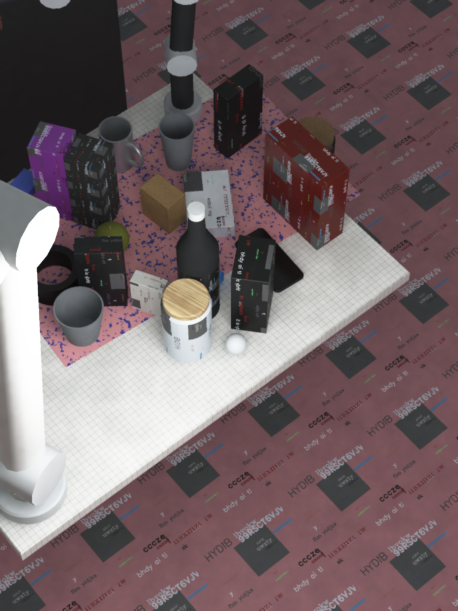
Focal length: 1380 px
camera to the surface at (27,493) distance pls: 225 centimetres
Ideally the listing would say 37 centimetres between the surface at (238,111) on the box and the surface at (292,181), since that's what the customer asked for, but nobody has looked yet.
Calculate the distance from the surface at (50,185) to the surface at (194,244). 38 centimetres
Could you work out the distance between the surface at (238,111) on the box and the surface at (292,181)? 21 centimetres
